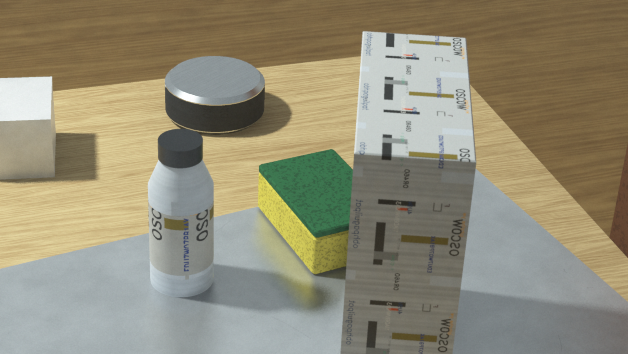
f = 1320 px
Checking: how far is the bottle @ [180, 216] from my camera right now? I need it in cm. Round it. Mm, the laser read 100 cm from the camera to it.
100
